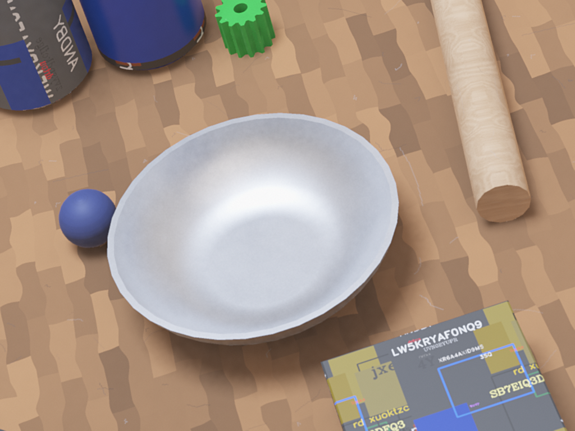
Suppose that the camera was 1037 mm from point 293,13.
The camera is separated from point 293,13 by 1037 mm.
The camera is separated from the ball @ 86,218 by 921 mm.
